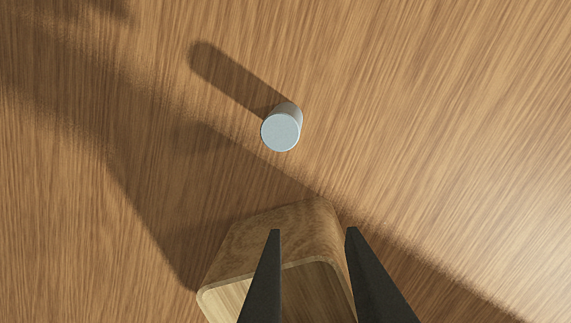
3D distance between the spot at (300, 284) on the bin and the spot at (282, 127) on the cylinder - 176 millimetres
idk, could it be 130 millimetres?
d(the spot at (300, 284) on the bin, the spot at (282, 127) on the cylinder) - 176 millimetres
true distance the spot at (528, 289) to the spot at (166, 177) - 350 millimetres
